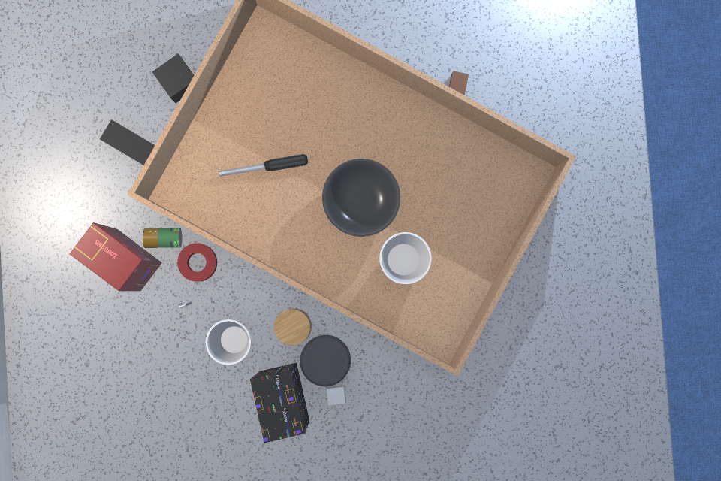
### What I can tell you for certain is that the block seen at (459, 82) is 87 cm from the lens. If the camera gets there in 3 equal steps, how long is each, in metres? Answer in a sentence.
That comes to 0.29 m.

